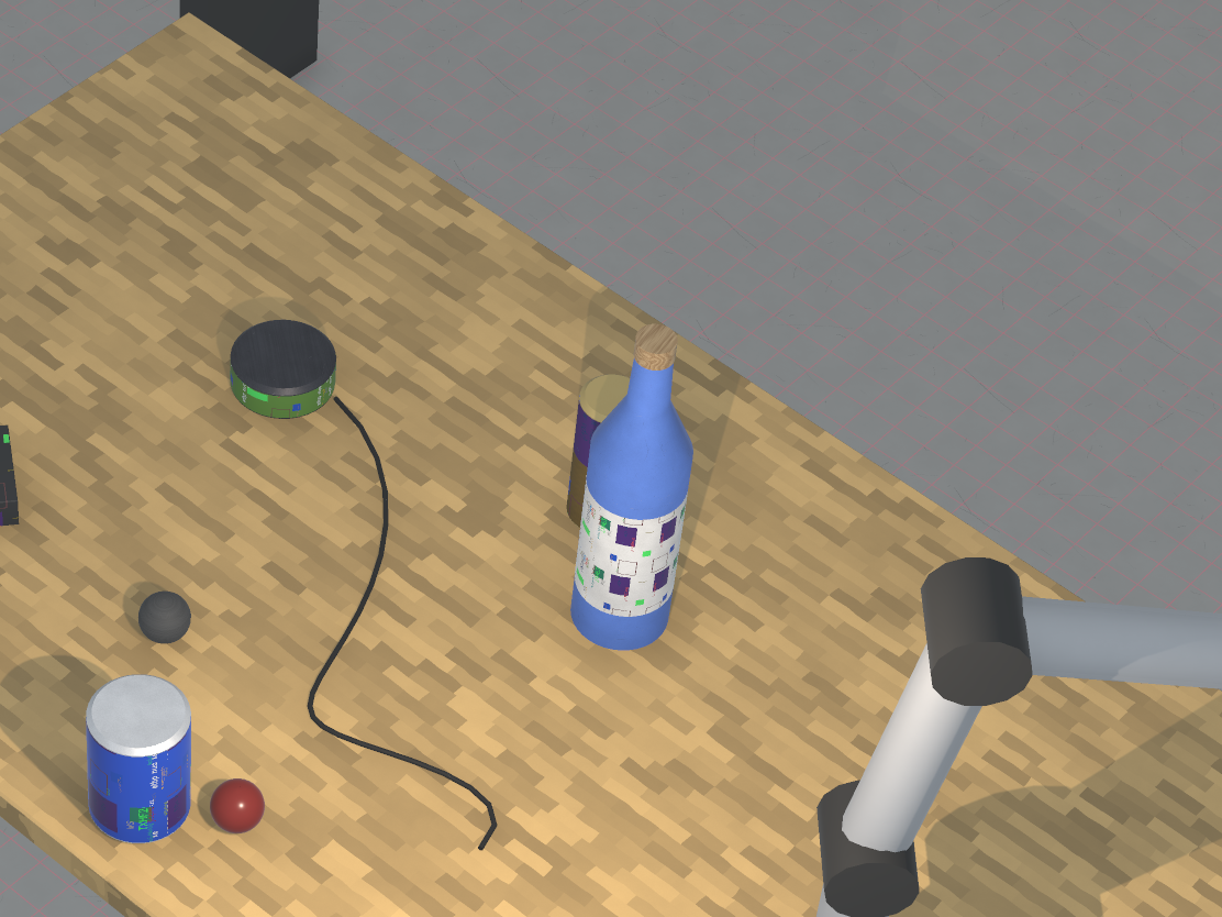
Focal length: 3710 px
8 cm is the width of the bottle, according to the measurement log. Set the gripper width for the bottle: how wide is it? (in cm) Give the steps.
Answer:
Real size ≈ 8.0 cm (given)
Answer: 8.0 cm
